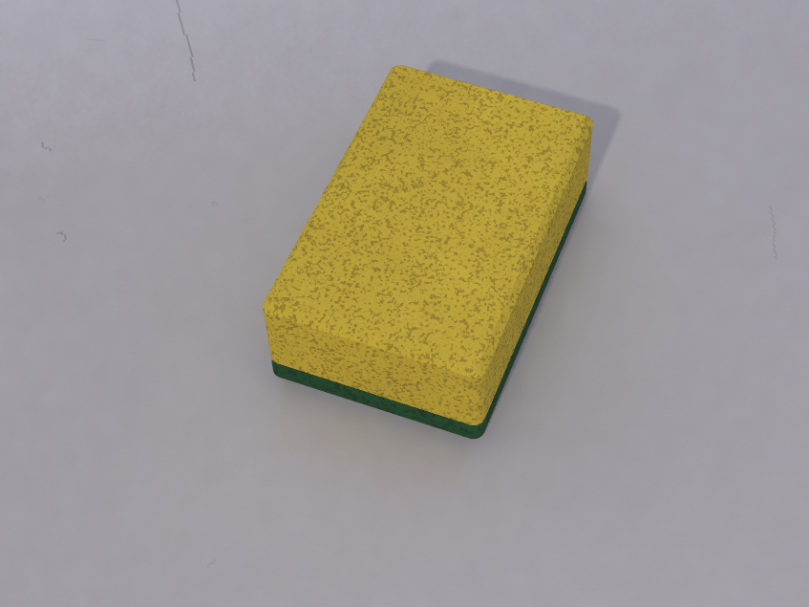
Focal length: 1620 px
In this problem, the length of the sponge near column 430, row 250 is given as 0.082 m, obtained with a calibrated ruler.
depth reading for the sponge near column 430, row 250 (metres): 0.36
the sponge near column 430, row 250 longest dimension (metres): 0.082
